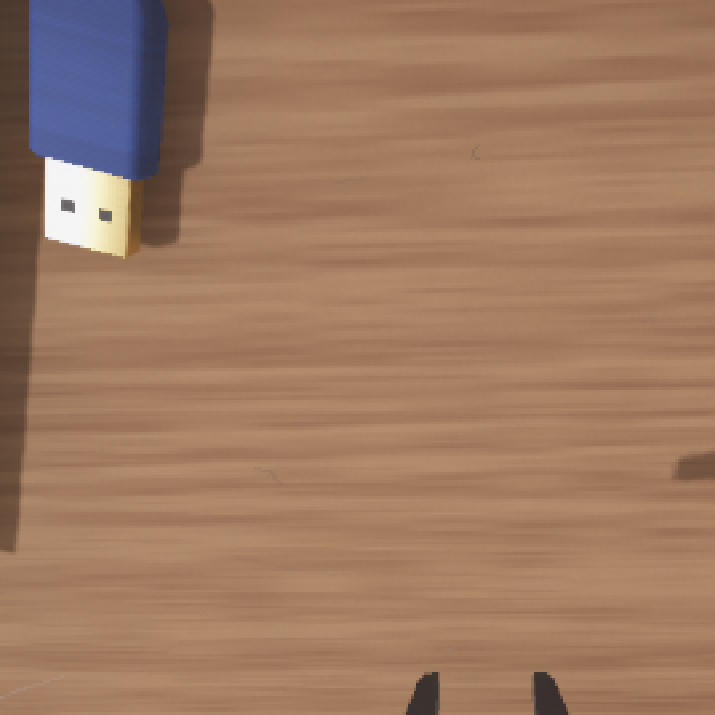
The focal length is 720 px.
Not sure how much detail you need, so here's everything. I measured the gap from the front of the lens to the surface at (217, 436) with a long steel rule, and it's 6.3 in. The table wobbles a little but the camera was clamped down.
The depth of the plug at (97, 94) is 5 in.
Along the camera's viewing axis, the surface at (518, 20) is 4.7 in out.
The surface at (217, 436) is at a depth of 6.3 in.
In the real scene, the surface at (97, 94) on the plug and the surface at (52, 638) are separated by 5.2 in, point to point.
